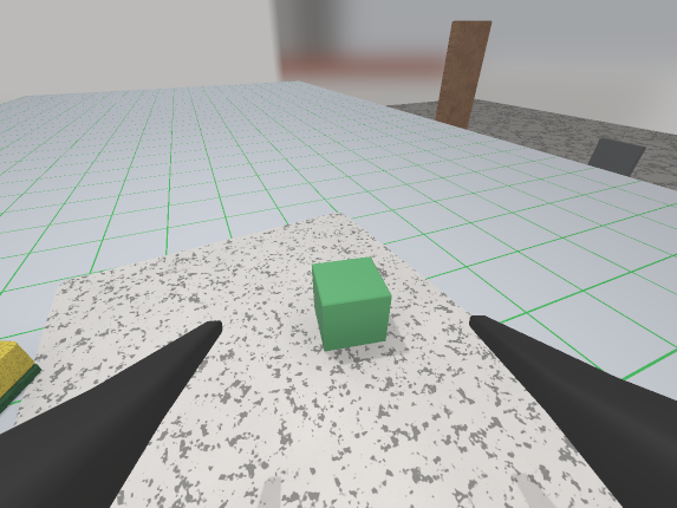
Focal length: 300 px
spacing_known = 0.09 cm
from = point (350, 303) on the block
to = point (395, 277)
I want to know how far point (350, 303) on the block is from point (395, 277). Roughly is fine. Roughly 0.09m. The 0.09 cm figure must have the wrong number or unit.
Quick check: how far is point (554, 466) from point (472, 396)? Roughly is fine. about 0.04m
